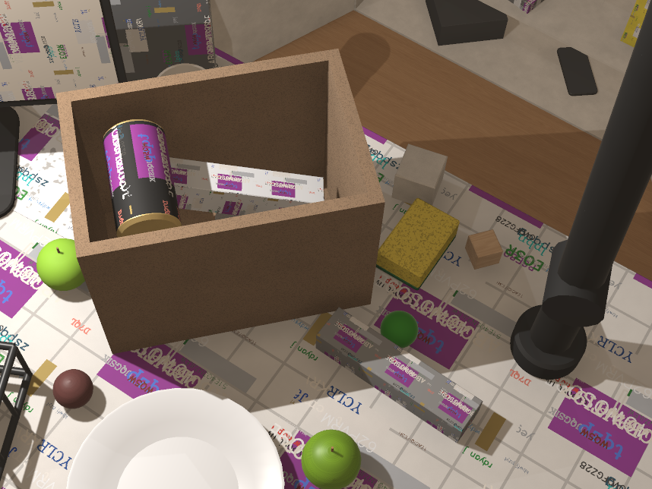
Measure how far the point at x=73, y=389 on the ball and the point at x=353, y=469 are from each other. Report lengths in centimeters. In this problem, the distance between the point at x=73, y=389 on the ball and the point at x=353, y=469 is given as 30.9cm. 30.9 cm.
